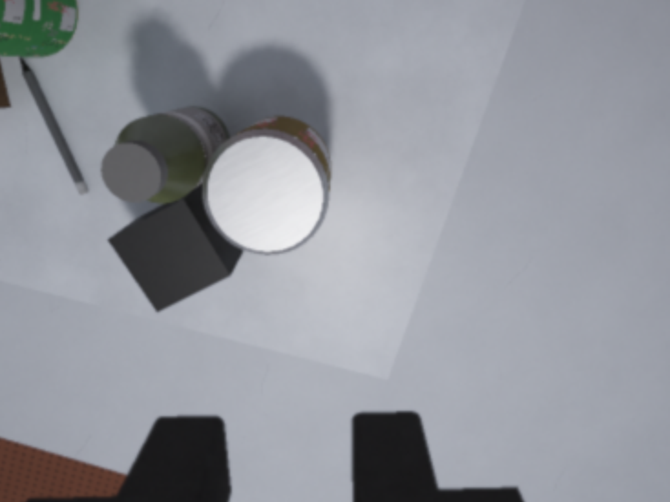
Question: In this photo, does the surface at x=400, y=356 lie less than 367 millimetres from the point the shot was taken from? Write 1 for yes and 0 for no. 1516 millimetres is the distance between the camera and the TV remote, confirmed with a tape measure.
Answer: 0.

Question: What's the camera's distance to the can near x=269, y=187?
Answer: 339 millimetres.

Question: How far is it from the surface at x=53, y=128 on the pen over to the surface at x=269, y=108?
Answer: 155 millimetres.

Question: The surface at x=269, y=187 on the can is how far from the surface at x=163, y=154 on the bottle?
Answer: 60 millimetres.

